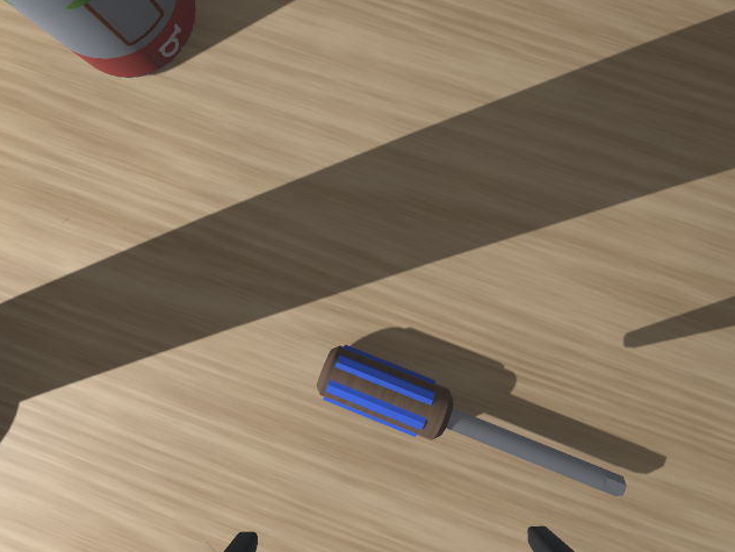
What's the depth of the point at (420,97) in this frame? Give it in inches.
9 inches

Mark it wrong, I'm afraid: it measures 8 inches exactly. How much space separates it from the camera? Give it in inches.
8 inches

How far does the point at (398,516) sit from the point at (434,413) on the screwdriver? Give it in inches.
2 inches

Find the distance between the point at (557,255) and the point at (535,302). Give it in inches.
1 inch

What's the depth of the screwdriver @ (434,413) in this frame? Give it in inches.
7 inches

